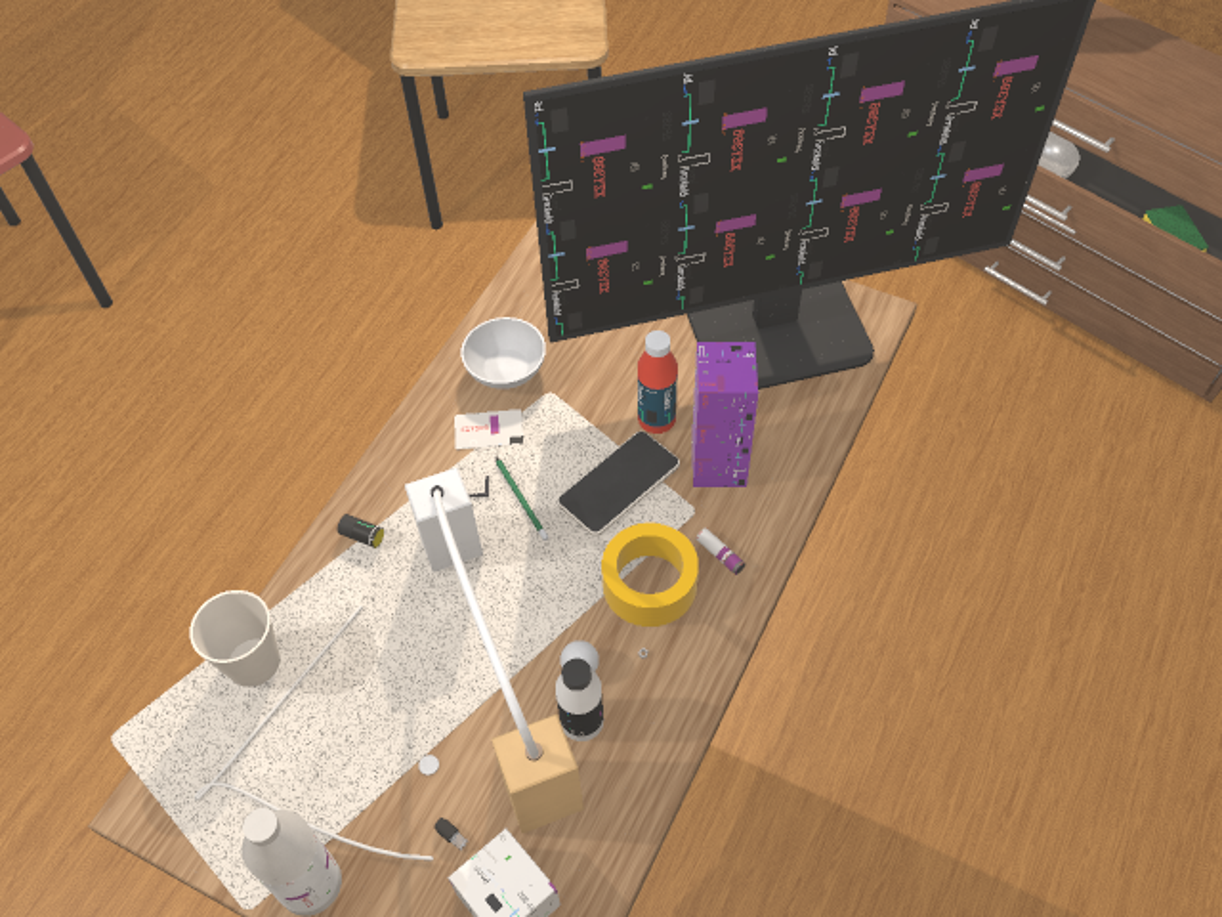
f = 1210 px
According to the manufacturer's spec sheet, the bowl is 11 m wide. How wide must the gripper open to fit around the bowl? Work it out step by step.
11 m can't be right, so I'll go by the picture.
Depth ≈ 158.9 cm
Edge pixels: (463, 353), (545, 353)
Size in the image = 545 − 463 = 82 px
Actual size = depth × size in the image / focal length = 158.9 × 82 / 1210 = 10.8 cm
